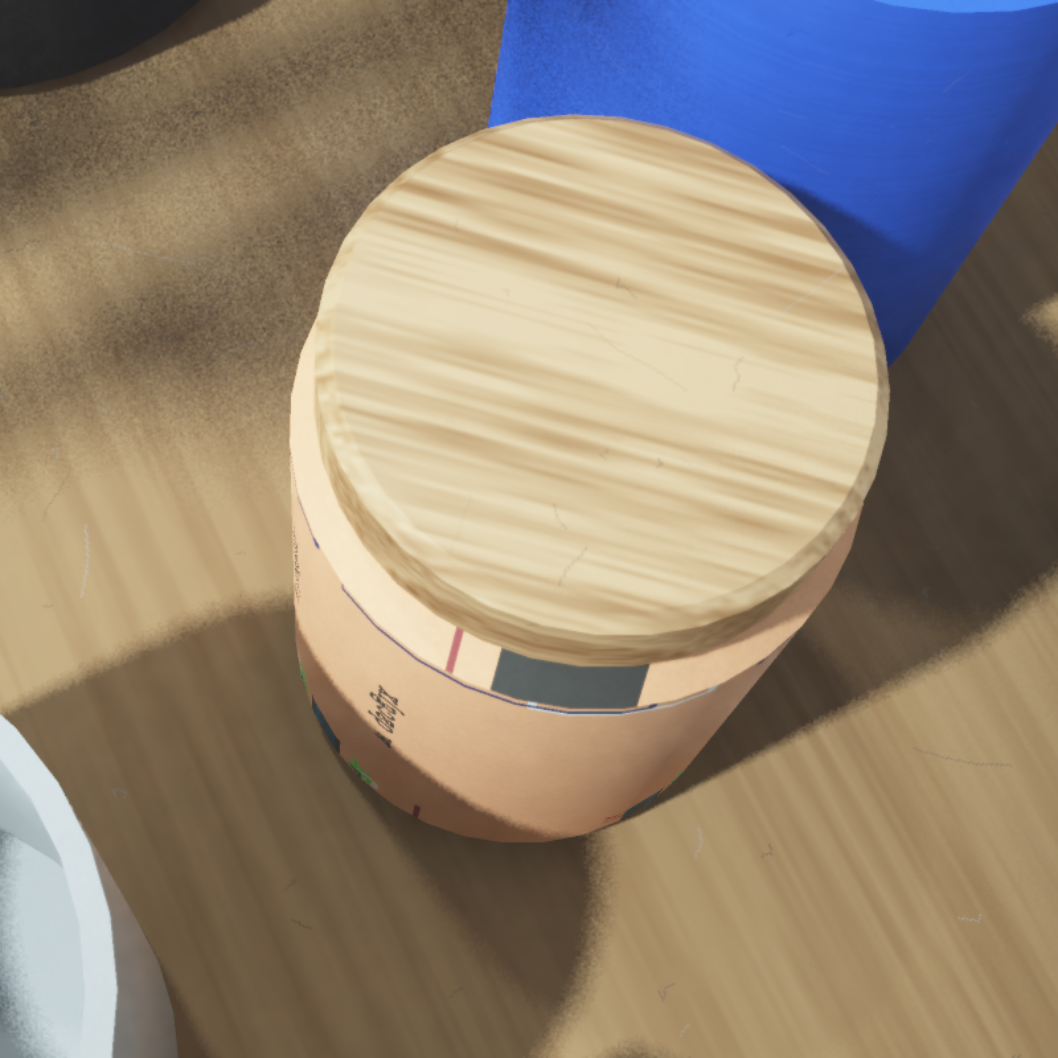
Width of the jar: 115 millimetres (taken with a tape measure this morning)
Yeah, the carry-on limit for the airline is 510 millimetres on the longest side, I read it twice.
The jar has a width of 115 millimetres.
